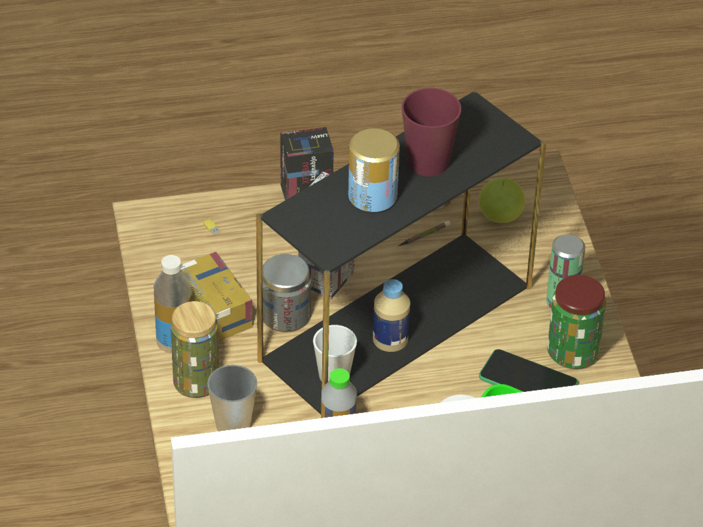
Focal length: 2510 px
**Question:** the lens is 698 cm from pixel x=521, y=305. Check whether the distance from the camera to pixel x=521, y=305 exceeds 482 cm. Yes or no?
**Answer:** yes

